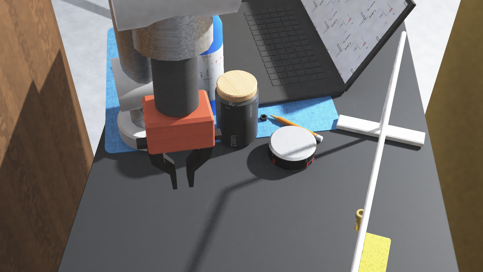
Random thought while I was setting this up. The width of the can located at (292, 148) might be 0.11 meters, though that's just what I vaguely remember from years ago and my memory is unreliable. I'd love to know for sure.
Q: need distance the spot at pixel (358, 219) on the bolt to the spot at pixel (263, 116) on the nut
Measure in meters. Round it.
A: My estimate is 0.36 meters.
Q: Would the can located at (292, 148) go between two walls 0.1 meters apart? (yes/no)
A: Yes.
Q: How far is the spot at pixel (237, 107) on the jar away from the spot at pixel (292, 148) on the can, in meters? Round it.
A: Around 0.12 meters, point to point.
